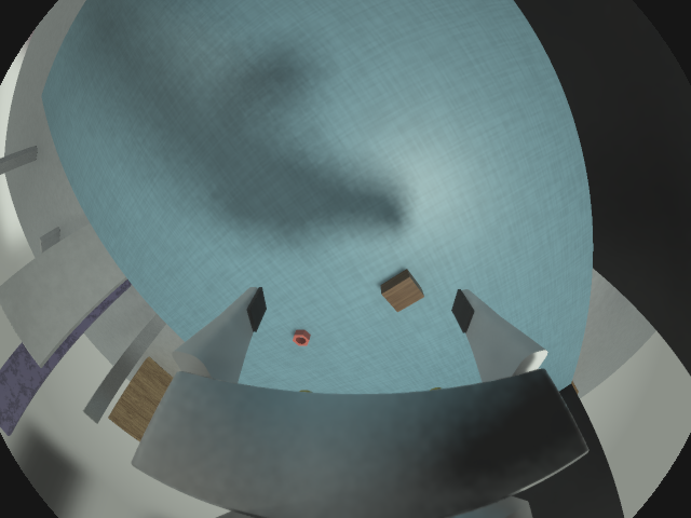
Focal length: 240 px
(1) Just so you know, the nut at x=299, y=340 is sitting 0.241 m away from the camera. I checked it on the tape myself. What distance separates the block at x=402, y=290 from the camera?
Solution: about 0.193 m
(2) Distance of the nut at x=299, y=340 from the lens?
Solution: 0.241 m
